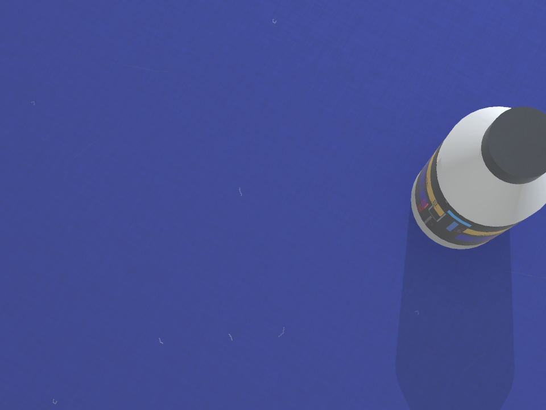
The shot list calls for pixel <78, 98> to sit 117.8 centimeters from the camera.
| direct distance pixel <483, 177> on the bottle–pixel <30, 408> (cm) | 26.3 |
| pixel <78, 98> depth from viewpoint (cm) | 53.2 |
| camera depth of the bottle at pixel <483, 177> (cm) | 41.1 |
